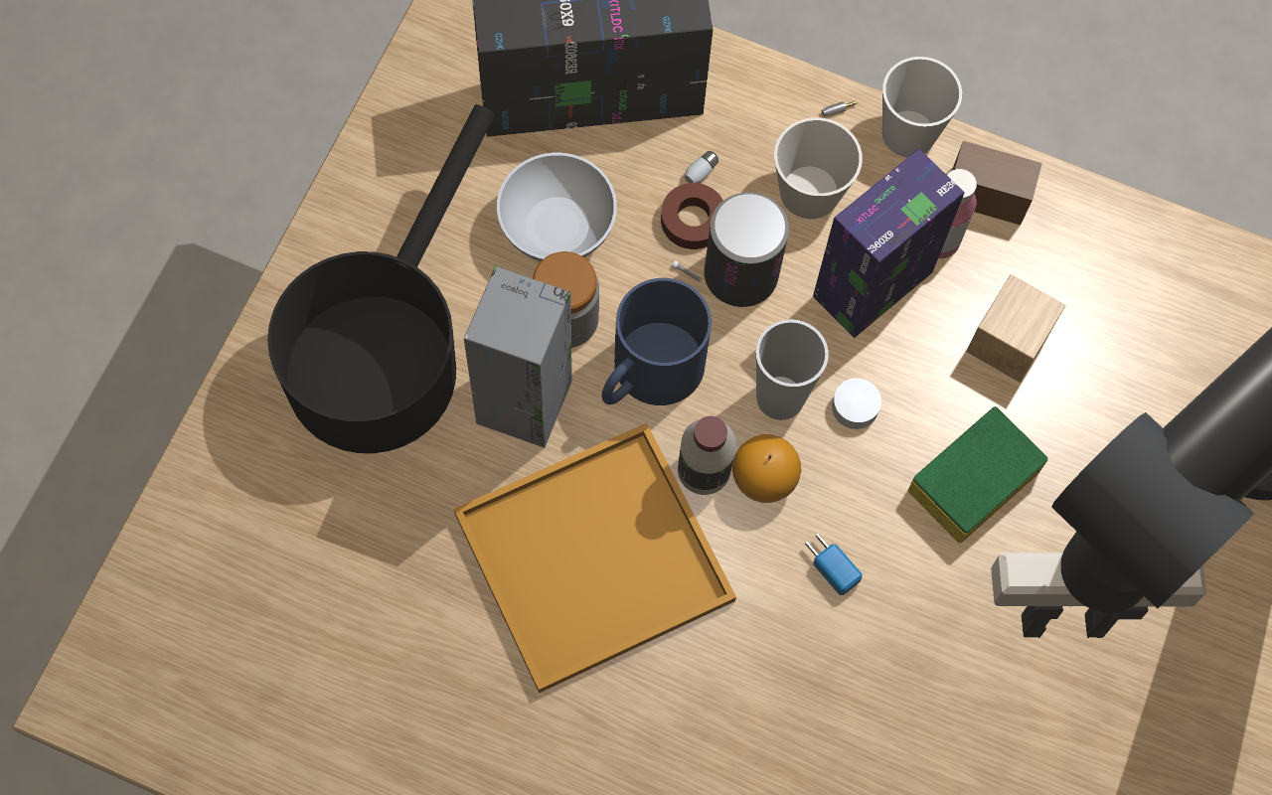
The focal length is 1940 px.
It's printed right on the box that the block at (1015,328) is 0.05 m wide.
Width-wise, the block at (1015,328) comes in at 0.05 m.
